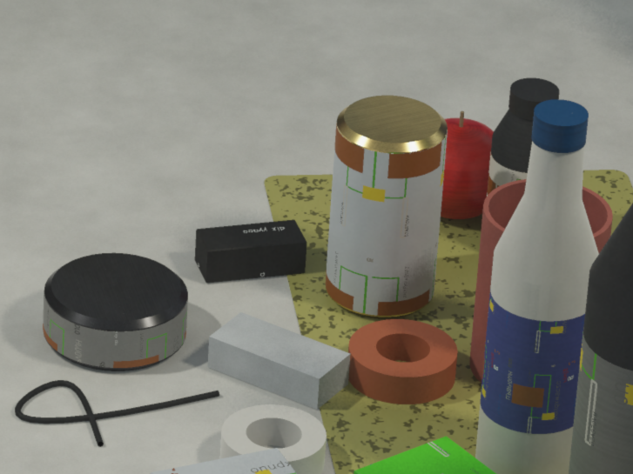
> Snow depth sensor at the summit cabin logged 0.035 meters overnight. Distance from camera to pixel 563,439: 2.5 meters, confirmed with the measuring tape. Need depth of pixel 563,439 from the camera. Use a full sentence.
Along the camera's viewing axis, pixel 563,439 is 2.5 meters out.
